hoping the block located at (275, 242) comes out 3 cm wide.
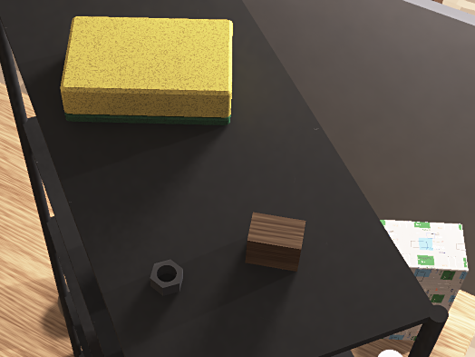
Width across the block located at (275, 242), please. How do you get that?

Distance from the camera ≈ 45.1 cm
Edges: (247, 237), (301, 246)
Span in the image = √((301 − 247)² + (246 − 237)²) = 55 px
Focal length ≈ 850 px
True span = distance from the camera × span in the image / focal length = 45.1 × 55 / 850 = 2.9 cm
